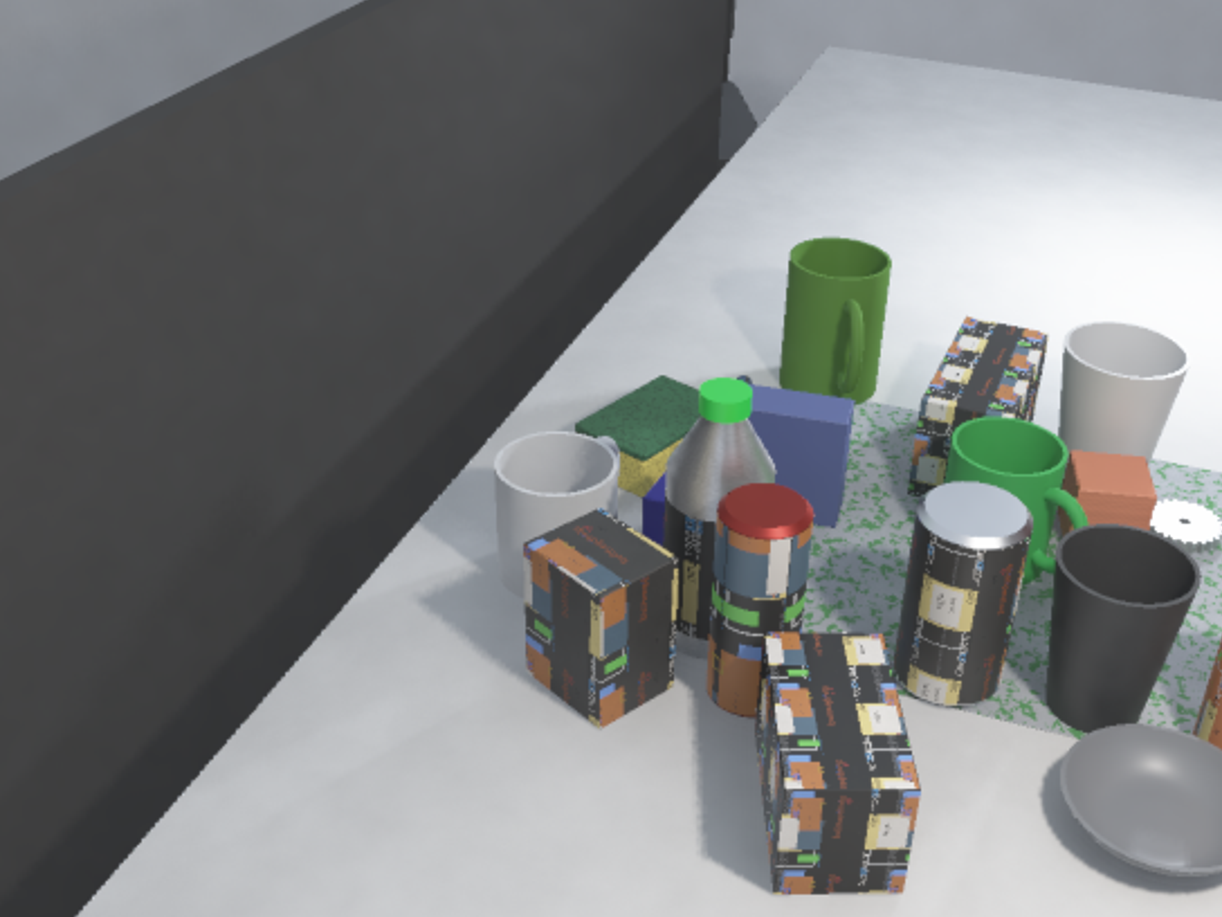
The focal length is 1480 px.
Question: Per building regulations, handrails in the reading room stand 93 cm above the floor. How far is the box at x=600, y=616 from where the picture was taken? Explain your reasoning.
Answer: True size: about 8.6 cm
Edge pixels: (526, 618), (675, 618)
Size in pixels = 675 - 526 = 149 px
Depth = focal length * true size / size in pixels = 1480 * 8.6 / 149 = 85.4 cm
